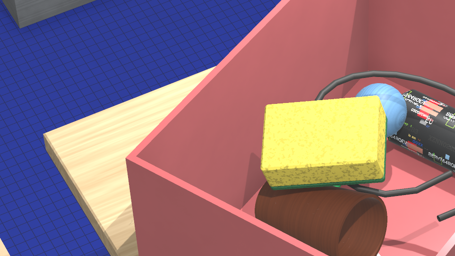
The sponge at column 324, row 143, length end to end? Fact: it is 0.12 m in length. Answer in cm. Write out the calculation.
Actual span = 12.0 cm (given)
Answer: 12.0 cm
